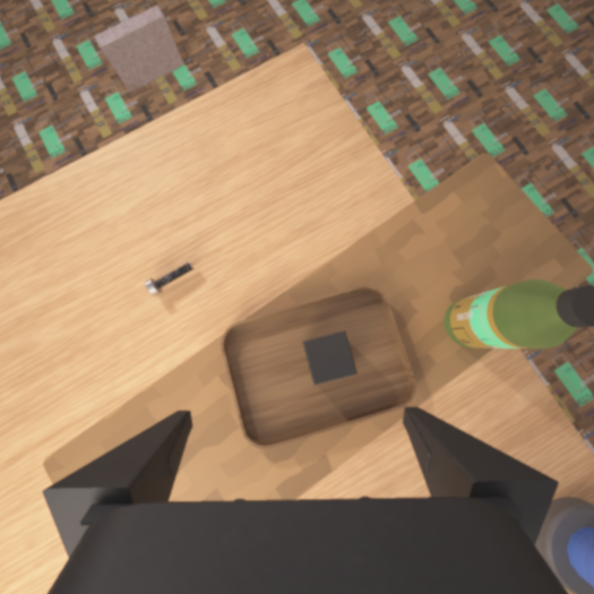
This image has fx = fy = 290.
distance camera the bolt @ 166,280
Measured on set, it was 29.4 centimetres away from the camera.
29.4 centimetres from the camera.
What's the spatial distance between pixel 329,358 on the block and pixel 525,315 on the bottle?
It comes to 14.2 centimetres.
